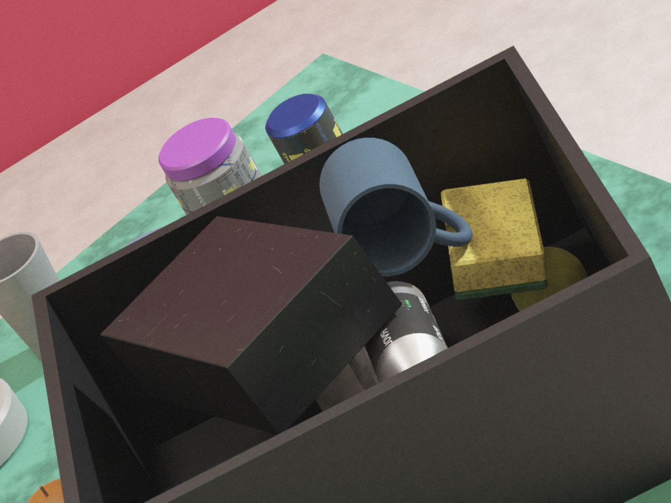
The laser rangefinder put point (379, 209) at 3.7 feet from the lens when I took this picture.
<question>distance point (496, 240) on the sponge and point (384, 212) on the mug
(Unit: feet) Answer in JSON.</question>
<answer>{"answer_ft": 0.2}</answer>
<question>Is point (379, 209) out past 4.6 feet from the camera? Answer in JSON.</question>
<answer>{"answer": false}</answer>
